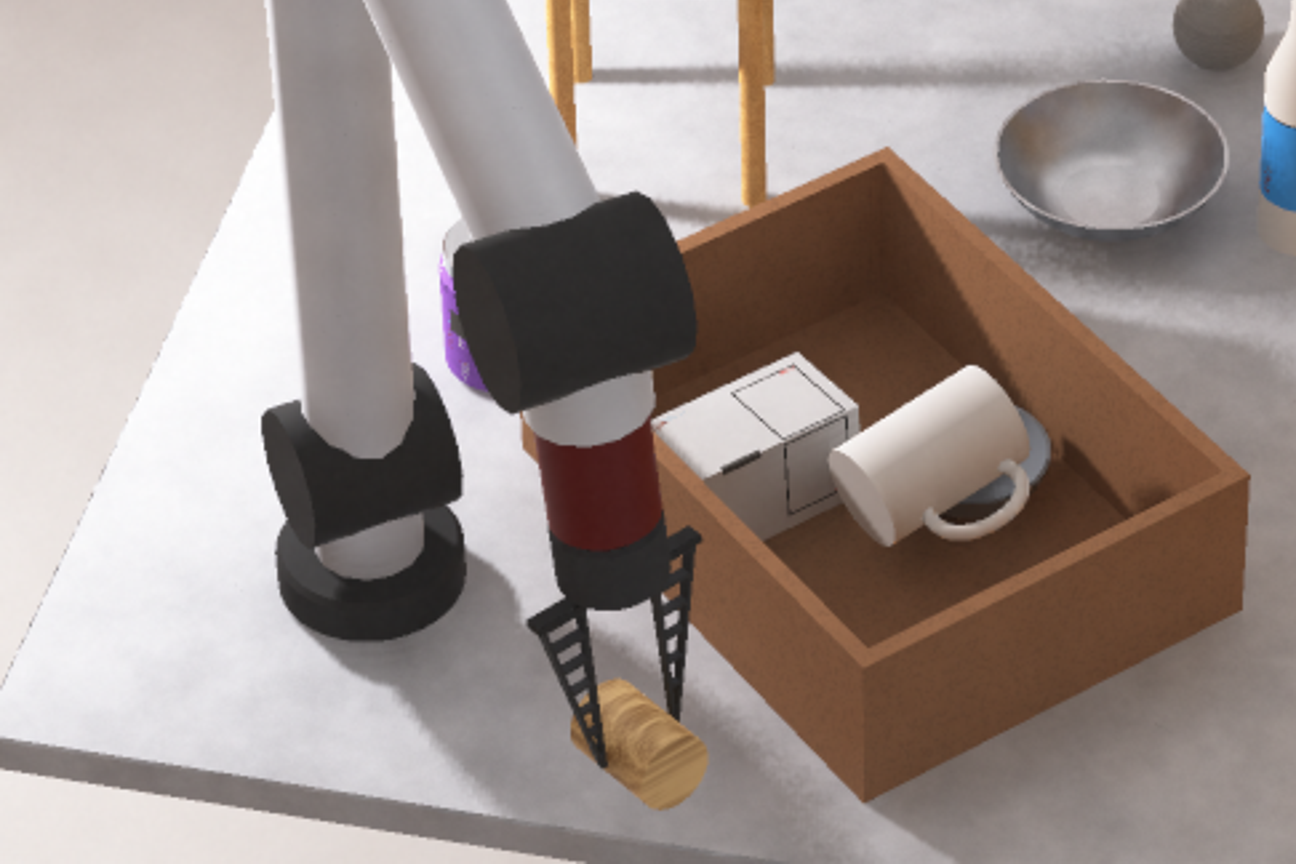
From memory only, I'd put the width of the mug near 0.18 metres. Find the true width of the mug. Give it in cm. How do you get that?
Distance ≈ 350.8 cm
Edges: (860, 524), (1023, 421)
Size in the image = √((1023 − 860)² + (524 − 421)²) = 193 px
Focal length ≈ 5420 px
Physical size = distance × size in the image ÷ focal length = 350.8 × 193 ÷ 5420 = 12.5 cm
